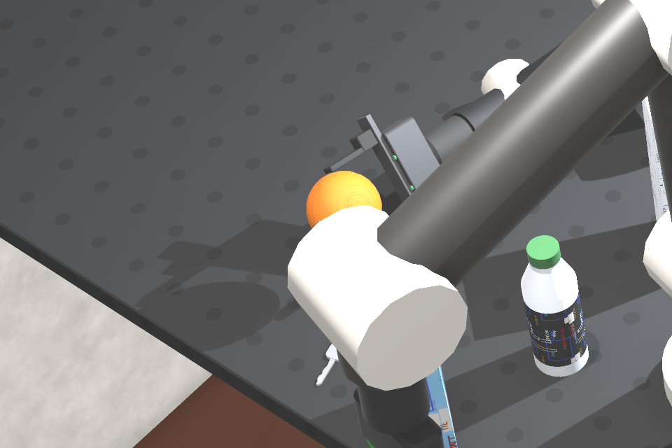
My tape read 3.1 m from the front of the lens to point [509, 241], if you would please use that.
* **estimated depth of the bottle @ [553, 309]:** 2.85 m
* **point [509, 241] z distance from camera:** 3.1 m
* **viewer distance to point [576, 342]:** 2.9 m
